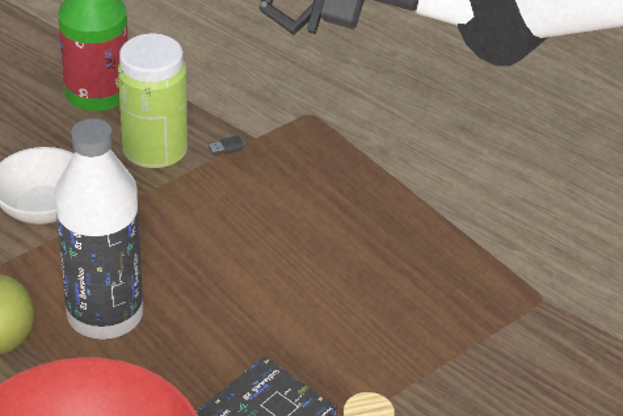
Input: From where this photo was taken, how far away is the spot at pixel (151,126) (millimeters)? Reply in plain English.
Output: It's roughly 1406 millimetres from the lens.
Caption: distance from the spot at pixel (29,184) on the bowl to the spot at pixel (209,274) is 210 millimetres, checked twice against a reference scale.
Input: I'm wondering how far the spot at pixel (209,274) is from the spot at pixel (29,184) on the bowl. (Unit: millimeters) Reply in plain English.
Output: 210 millimetres
